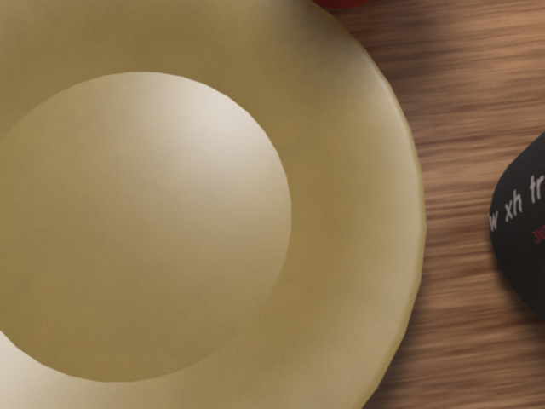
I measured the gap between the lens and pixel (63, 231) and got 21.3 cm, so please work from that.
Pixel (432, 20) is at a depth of 24.7 cm.
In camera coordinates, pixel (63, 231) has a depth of 21.3 cm.
